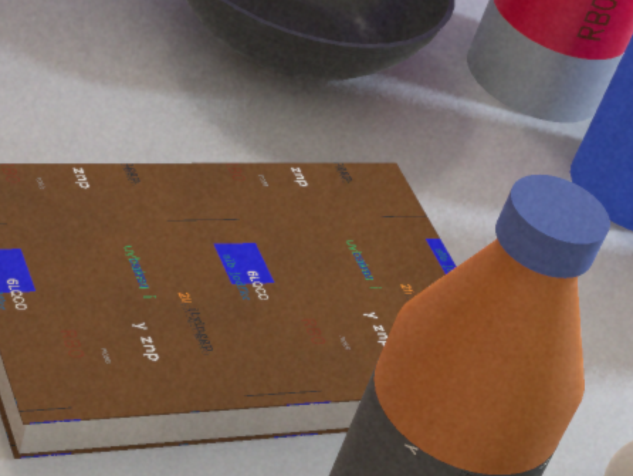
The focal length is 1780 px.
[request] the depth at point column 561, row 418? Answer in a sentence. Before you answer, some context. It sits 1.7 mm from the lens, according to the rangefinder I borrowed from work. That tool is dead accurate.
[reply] That 1.7 mm doesn't fit this picture. I'd estimate 525 mm.
